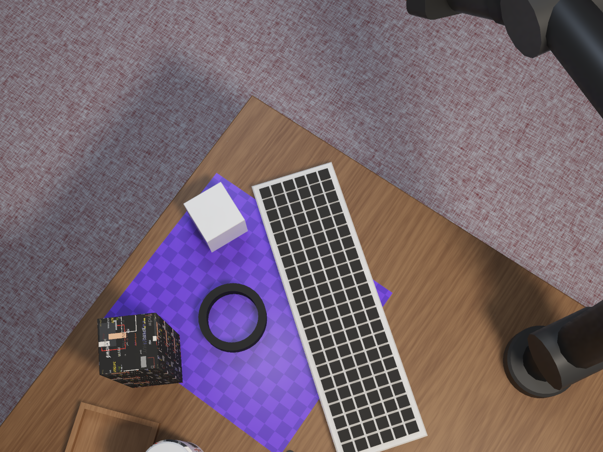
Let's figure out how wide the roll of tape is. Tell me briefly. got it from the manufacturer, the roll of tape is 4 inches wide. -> 4 inches wide.
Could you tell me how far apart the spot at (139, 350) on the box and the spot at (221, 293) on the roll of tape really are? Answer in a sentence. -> It comes to 9 inches.
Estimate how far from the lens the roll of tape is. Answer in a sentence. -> The depth is 49 inches.
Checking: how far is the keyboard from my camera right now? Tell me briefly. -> 49 inches.
